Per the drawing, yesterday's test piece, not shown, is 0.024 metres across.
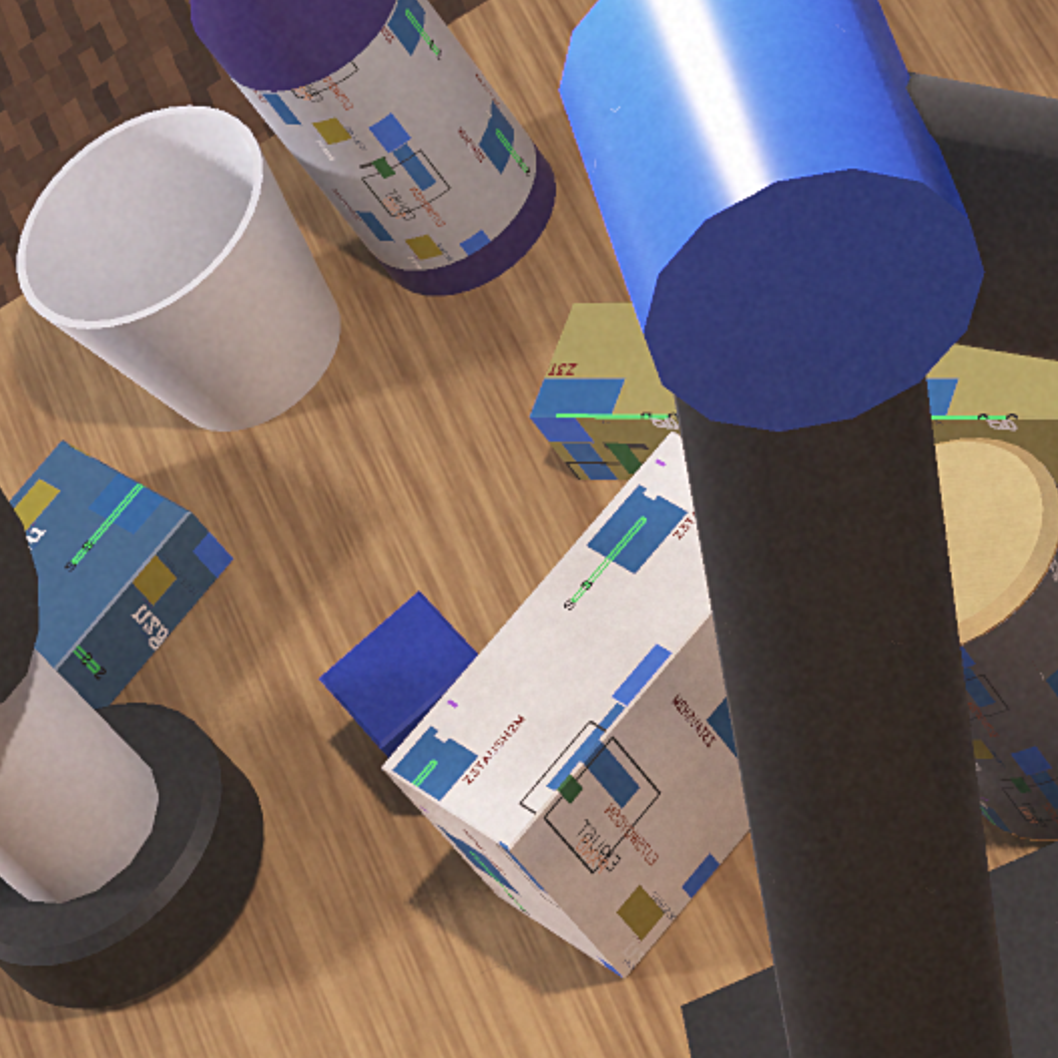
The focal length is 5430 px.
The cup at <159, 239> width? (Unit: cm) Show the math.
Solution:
Distance from the camera ≈ 178.5 cm
Opposite edges: (69, 335), (295, 222)
Size in pixels = √((295 − 69)² + (335 − 222)²) = 253 px
True size = distance from the camera × size in pixels / focal length = 178.5 × 253 / 5430 = 8.3 cm
